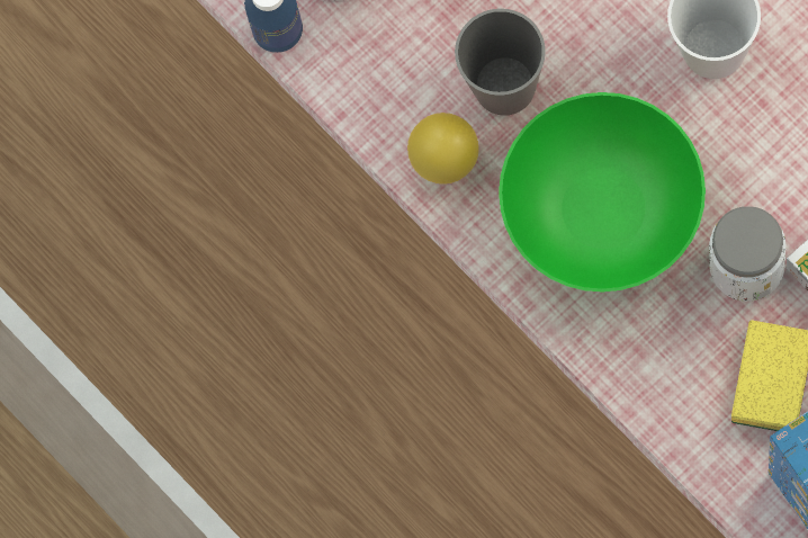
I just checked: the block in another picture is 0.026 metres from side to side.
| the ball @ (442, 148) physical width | 0.06 metres |
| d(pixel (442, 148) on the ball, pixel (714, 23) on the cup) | 0.29 metres |
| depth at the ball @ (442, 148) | 4.59 metres |
